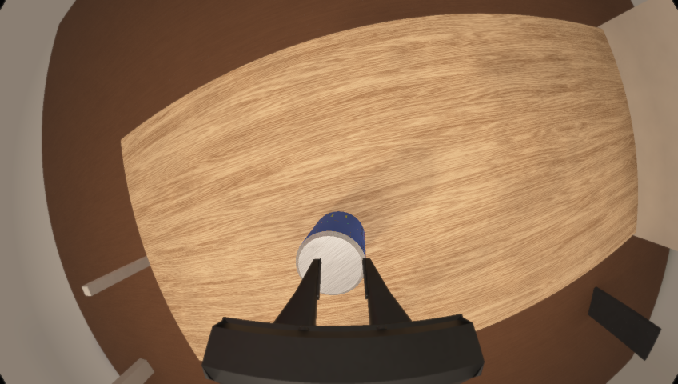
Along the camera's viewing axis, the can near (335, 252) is 233 millimetres out.
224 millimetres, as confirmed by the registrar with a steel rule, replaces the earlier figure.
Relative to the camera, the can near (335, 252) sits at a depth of 224 millimetres.
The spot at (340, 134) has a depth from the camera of 315 millimetres.
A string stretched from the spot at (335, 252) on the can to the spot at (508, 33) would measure 437 millimetres.
